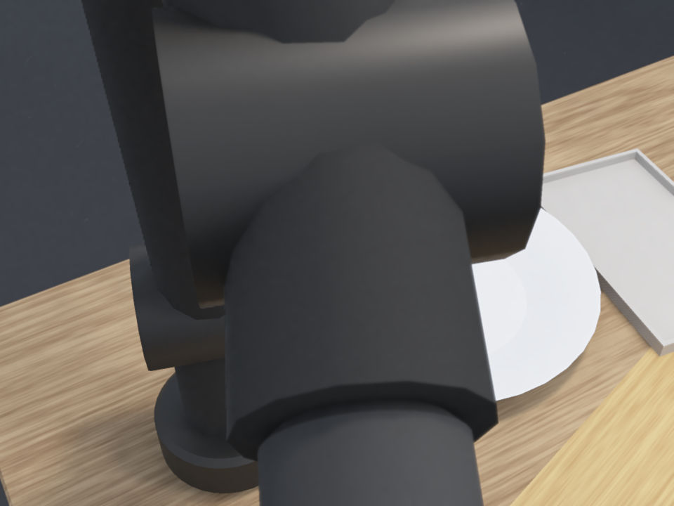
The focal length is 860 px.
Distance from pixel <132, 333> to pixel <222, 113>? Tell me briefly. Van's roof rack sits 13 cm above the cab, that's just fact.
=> 48 cm or so.
